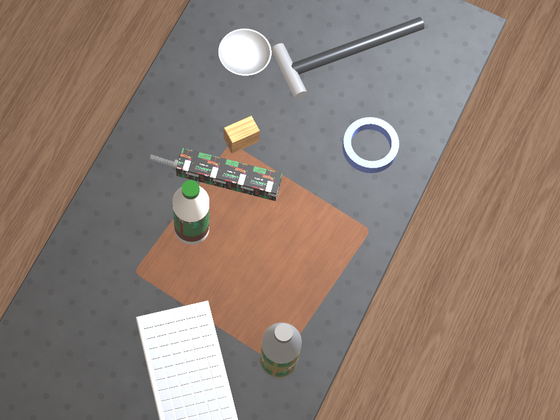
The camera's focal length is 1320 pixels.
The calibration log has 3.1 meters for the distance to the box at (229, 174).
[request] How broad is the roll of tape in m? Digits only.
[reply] 0.13
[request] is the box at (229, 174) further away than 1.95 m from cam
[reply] Yes
